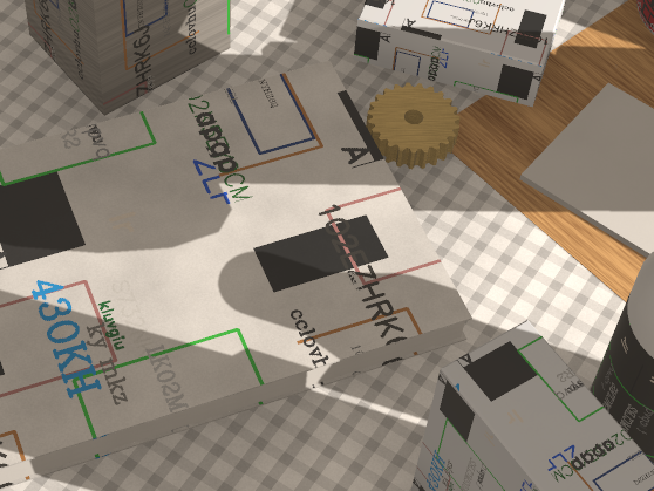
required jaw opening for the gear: 4.1 cm
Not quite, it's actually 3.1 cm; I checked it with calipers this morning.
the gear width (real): 3.1 cm
